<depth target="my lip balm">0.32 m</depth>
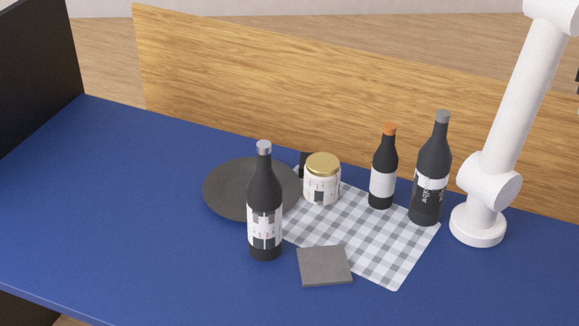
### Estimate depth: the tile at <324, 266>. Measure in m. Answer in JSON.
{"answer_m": 1.46}

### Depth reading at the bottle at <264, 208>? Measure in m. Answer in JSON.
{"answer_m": 1.37}

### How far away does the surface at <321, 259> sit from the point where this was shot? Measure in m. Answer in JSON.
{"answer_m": 1.47}

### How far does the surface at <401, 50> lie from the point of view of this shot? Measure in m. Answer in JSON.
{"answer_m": 3.6}

